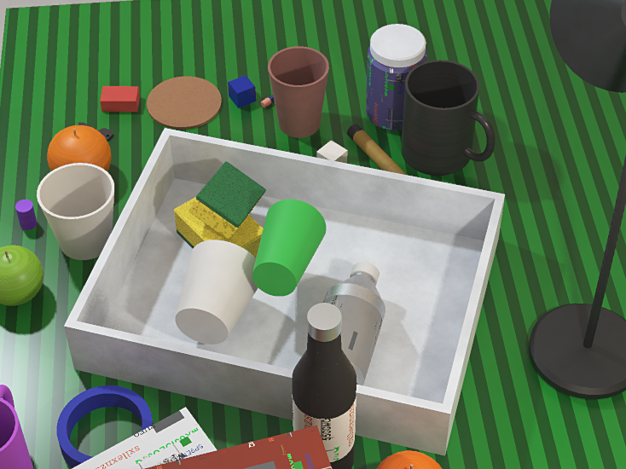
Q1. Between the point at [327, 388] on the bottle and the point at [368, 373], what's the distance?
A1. About 202 millimeters

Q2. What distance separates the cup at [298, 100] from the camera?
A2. About 1577 millimeters

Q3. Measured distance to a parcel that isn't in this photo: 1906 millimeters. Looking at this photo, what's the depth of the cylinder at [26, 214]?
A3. About 1517 millimeters

